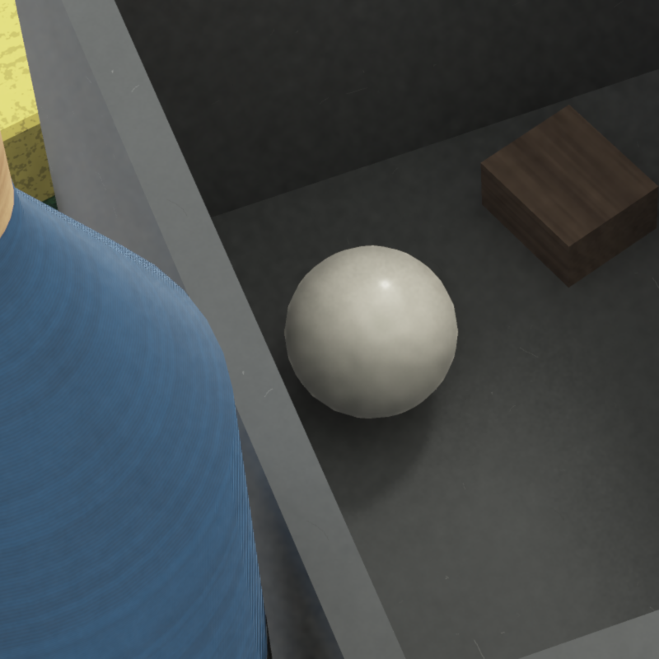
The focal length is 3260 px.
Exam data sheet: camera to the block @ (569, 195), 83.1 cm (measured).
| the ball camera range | 78.8 cm |
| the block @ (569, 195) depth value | 83.1 cm |
